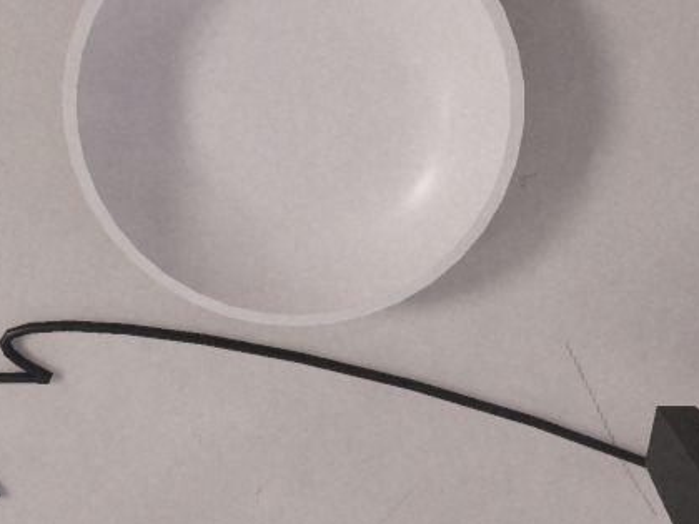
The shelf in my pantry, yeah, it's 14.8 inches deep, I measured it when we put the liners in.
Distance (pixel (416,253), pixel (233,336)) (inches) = 2.3
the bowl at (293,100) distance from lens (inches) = 7.8
